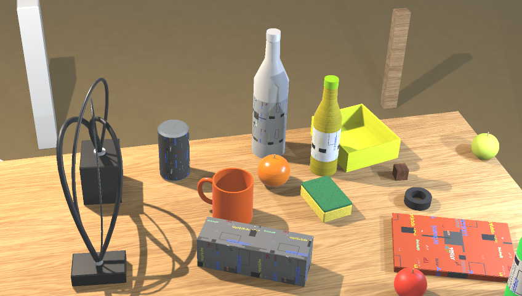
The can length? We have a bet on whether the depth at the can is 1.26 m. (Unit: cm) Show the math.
Depth ≈ 171.3 cm
Opposite edges: (173, 119), (174, 180)
Size in the image = sqrt((174 - 173)^2 + (180 - 119)^2) = 61 px
Focal length ≈ 800 px
Physical size = depth * size in the image / focal length = 171.3 * 61 / 800 = 13.1 cm
